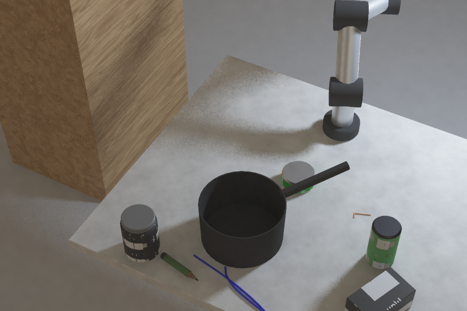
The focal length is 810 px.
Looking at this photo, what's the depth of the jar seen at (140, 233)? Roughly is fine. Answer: 6 ft
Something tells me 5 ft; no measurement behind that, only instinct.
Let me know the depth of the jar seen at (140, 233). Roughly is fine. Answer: 6 ft
